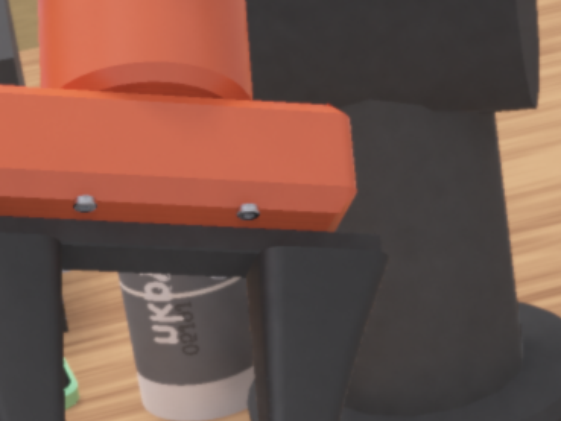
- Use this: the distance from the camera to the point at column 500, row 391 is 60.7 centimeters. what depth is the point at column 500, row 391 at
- 60.7 centimeters from the camera.
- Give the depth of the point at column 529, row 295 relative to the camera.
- 72.1 centimeters.
